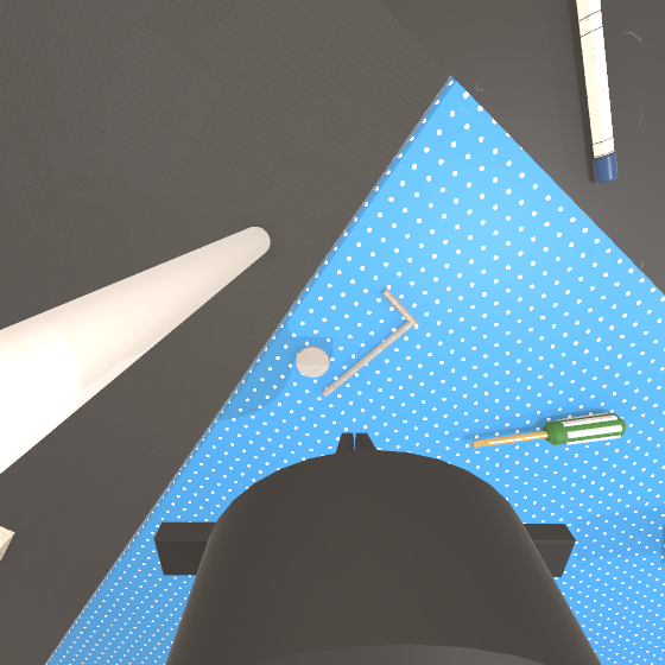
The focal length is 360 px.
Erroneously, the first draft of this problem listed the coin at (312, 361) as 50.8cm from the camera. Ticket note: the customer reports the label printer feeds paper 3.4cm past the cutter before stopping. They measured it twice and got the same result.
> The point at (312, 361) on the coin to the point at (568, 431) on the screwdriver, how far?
My estimate is 17.4cm.
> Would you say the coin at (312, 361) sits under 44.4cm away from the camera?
Yes.
